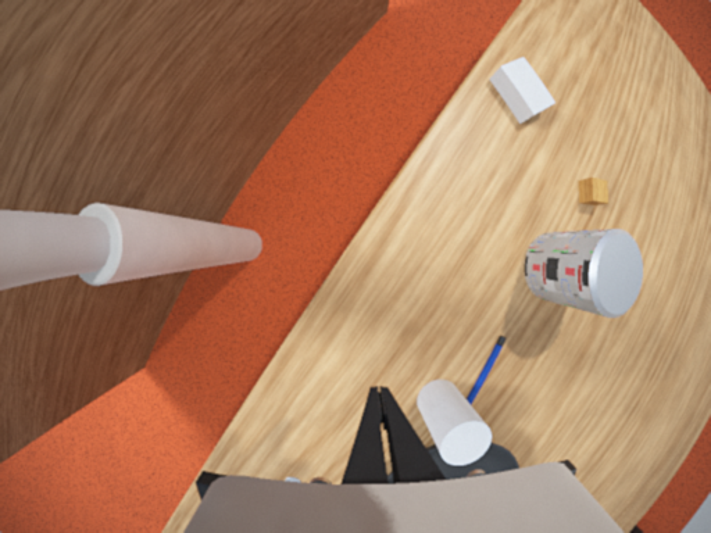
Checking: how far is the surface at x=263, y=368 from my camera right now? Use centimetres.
90.9cm.
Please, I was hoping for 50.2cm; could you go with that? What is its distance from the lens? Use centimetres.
90.9cm.
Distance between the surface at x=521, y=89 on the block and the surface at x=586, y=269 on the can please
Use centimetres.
19.5cm.
